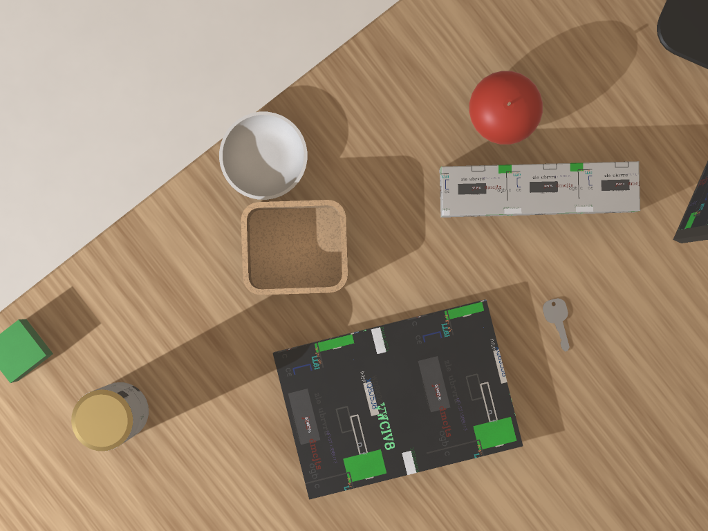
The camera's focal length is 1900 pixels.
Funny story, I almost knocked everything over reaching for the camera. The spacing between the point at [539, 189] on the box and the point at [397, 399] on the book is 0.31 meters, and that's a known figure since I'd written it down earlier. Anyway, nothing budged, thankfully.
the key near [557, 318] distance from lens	2.36 meters
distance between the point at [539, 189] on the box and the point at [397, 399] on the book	0.31 meters
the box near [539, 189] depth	2.31 meters
